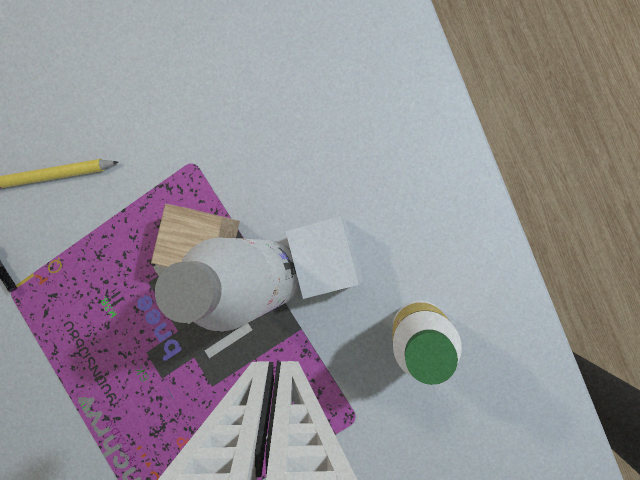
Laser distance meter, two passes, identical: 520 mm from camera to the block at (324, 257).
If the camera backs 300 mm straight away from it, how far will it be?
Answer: 820 mm.
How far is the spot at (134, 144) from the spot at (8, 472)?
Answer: 432 mm.
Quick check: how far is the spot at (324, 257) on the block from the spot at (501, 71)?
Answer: 1225 mm.
